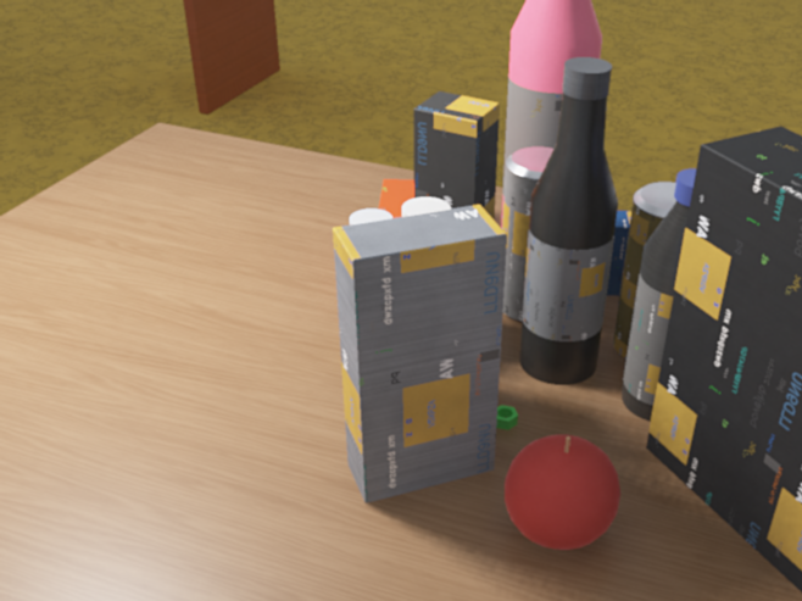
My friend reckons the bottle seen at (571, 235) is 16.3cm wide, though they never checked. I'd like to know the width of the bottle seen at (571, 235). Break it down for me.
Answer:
Distance ≈ 64.8 cm
Endpoints: (530, 218), (614, 224)
Size in pixels = √((614 − 530)² + (224 − 218)²) = 84 px
Focal length ≈ 960 px
Actual size = distance × size in pixels ÷ focal length = 64.8 × 84 ÷ 960 = 5.7 cm
